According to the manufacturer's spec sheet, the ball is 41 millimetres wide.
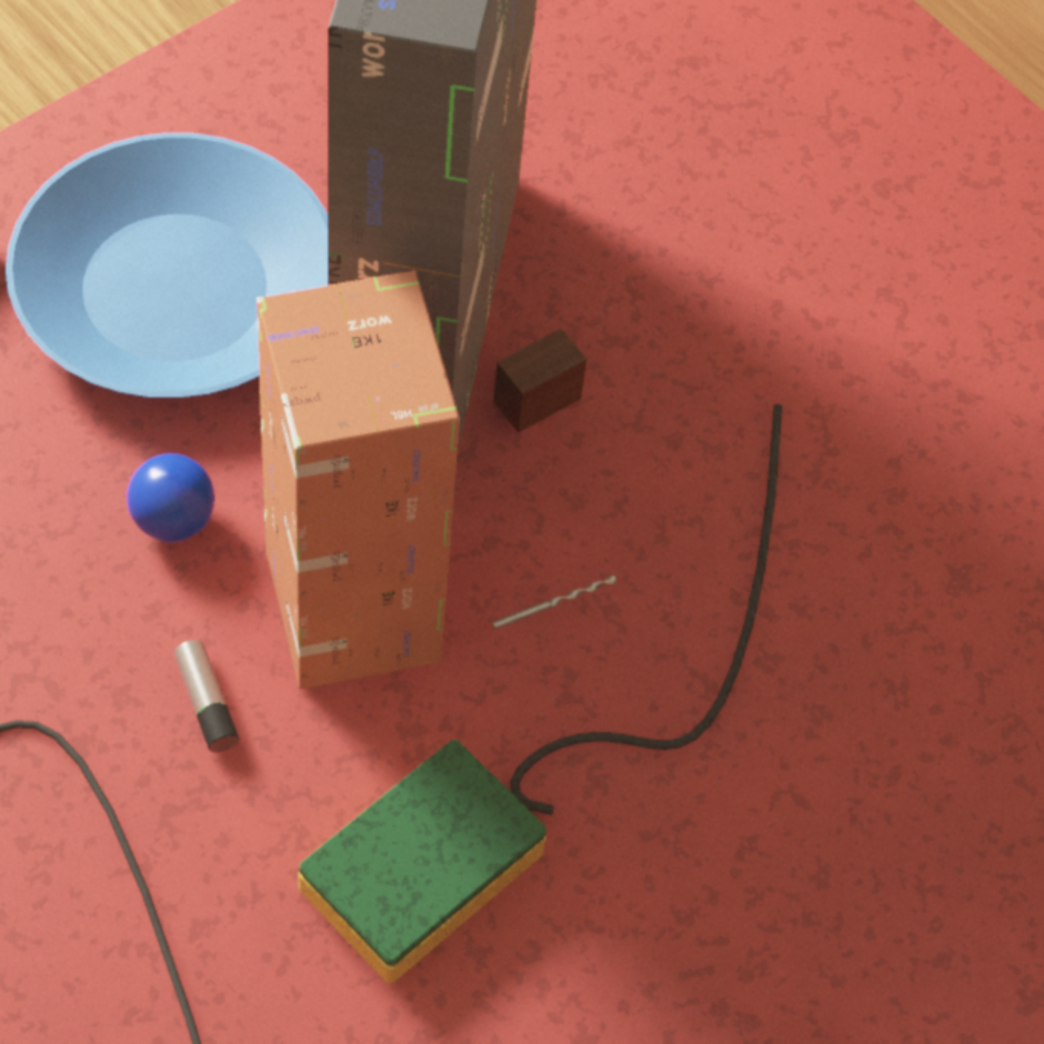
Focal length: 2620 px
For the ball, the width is 41 millimetres.
